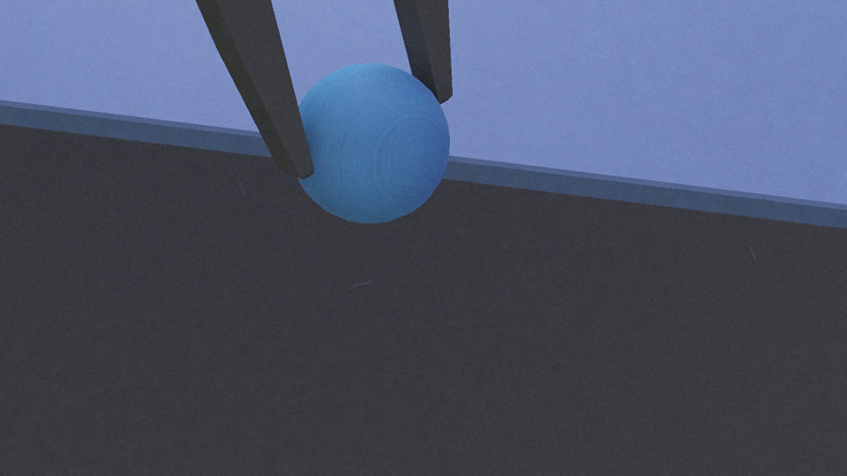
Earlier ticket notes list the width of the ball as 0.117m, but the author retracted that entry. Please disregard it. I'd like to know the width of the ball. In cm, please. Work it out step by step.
Depth ≈ 120.5 cm
Endpoints: (307, 142), (449, 144)
Size in pixels = √((449 - 307)² + (144 - 142)²) = 142 px
Focal length ≈ 2940 px
Actual size = depth · size in pixels / focal length = 120.5 · 142 / 2940 = 5.8 cm
